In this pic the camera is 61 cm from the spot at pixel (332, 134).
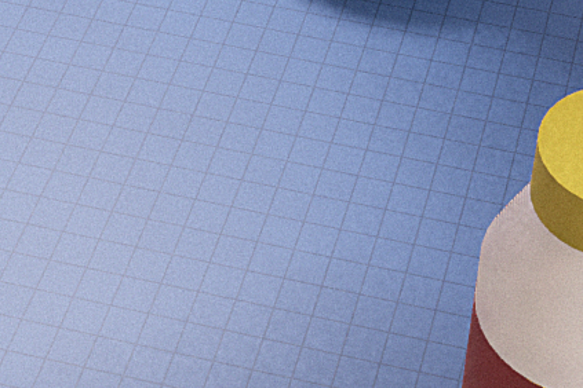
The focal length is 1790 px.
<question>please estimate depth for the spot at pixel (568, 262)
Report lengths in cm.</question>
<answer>41.5 cm</answer>
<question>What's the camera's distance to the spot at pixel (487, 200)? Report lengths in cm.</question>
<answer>59.1 cm</answer>
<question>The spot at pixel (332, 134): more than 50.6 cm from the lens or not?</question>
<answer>yes</answer>
